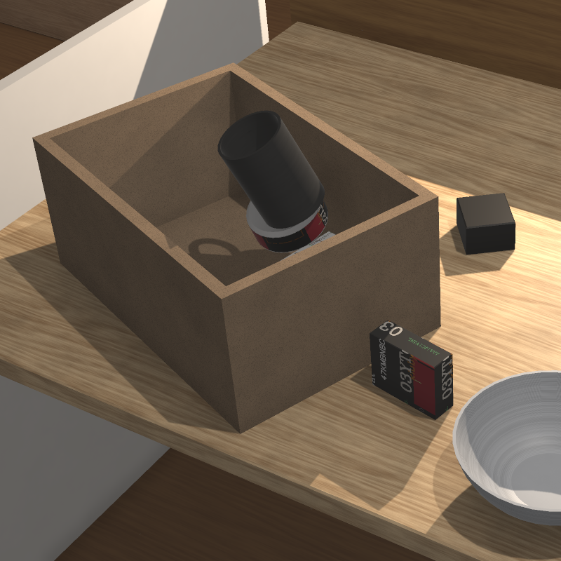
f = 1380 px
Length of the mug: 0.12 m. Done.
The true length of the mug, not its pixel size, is 0.12 m.
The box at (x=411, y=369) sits 1.32 m from the camera.
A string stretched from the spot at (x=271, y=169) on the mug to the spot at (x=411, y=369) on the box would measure 0.24 m.
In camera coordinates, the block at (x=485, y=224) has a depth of 1.53 m.
